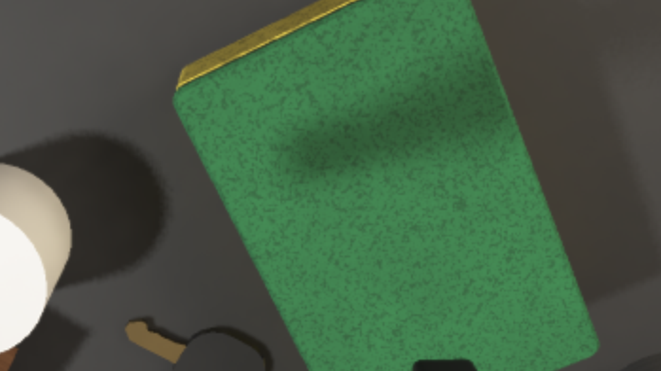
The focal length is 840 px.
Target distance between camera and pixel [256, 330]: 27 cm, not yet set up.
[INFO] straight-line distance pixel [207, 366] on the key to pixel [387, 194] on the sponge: 8.4 cm
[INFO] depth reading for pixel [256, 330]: 24.6 cm
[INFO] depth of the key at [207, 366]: 24.4 cm
